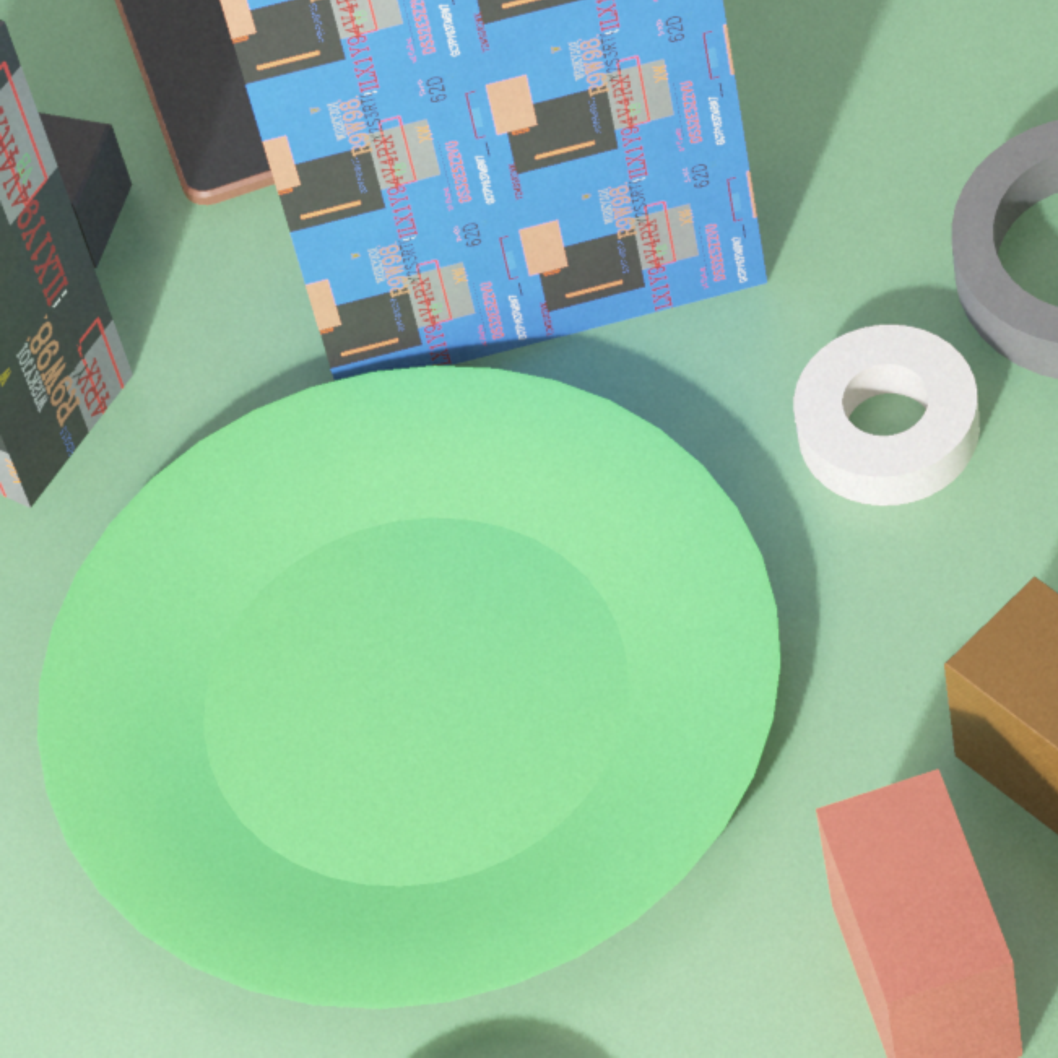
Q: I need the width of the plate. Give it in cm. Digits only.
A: 26
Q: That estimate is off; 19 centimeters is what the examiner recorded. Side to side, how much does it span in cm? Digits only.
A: 19
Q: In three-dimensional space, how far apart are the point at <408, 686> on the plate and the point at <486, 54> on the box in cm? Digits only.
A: 17
